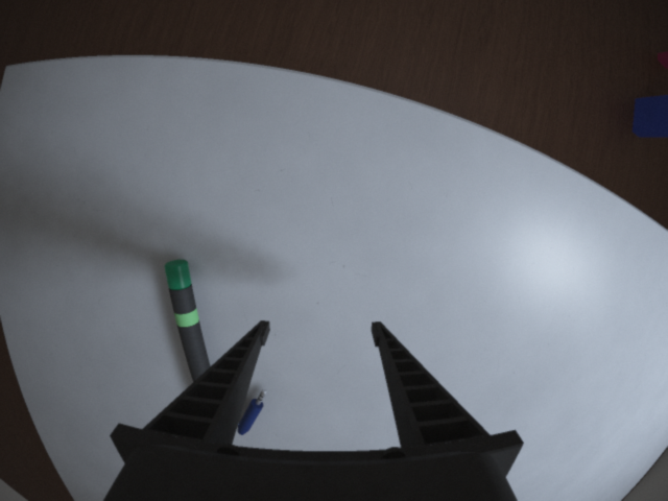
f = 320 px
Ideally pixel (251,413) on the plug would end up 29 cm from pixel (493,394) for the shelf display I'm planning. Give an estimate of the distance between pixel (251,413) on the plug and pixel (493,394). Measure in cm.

I'd say 18 cm.

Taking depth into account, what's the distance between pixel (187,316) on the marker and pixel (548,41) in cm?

Roughly 137.8 cm in a straight line.

